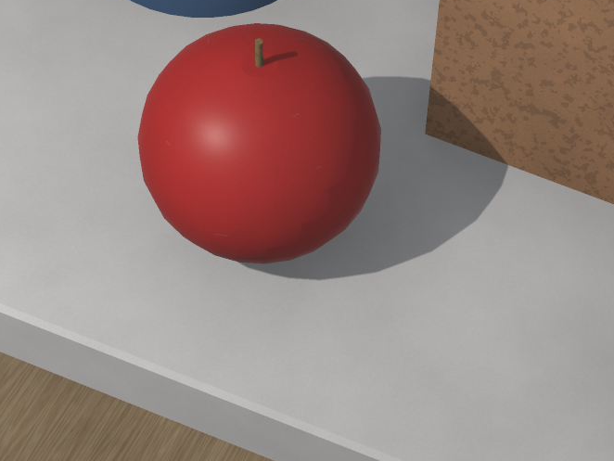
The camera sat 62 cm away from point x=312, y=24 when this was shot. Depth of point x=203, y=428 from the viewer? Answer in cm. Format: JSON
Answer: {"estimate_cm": 53.3}
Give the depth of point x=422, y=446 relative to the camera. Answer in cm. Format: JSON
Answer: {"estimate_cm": 50}
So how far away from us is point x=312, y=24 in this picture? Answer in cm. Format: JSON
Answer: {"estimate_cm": 62}
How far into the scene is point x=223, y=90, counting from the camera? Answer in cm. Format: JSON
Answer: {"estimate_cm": 49.5}
